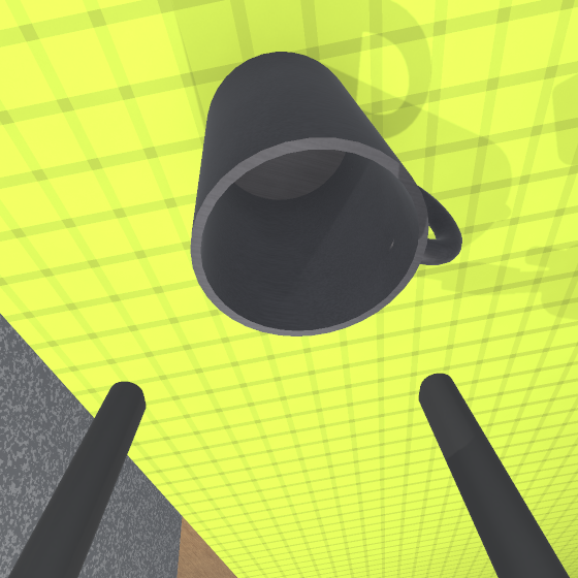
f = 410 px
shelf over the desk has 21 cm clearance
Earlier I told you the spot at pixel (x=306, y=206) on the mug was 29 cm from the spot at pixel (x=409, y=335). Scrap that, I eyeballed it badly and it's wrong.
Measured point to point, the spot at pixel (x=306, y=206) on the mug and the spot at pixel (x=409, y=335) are 15 cm apart.
